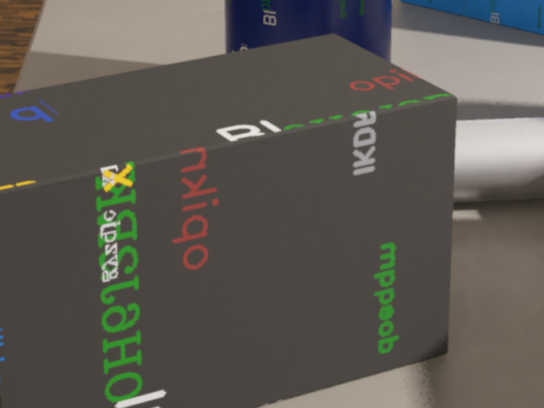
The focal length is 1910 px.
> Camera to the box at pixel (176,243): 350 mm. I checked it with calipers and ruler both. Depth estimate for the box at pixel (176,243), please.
350 mm
